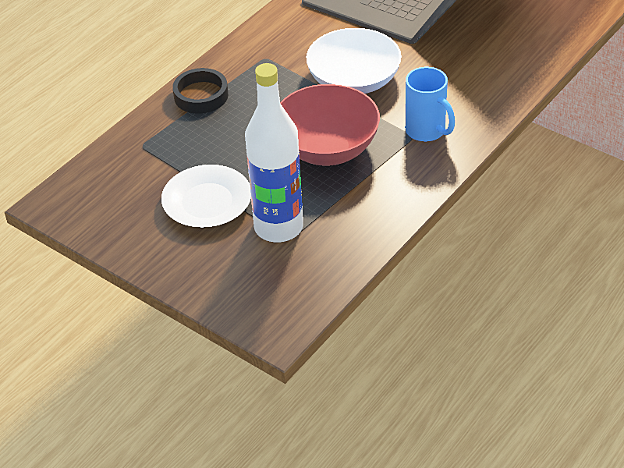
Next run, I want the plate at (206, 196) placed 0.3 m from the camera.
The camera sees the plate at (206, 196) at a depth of 2 m.
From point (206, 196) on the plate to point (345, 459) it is 0.7 m.
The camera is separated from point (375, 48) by 2.3 m.
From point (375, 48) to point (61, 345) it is 0.9 m.
